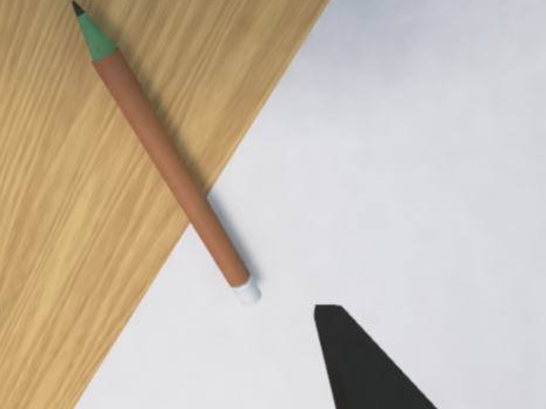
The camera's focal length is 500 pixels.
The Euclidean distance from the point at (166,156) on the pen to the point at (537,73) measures 0.133 m.
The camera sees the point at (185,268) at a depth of 0.217 m.
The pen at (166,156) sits 0.174 m from the camera.
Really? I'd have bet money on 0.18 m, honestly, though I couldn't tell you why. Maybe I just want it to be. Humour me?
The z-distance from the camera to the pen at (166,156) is 0.174 m.
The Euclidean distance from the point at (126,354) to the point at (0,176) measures 0.111 m.
